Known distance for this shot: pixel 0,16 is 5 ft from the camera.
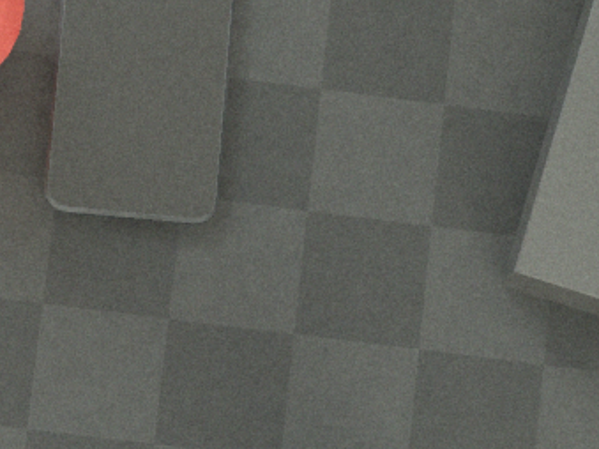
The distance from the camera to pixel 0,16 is 5 ft.
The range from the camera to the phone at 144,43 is 5 ft.
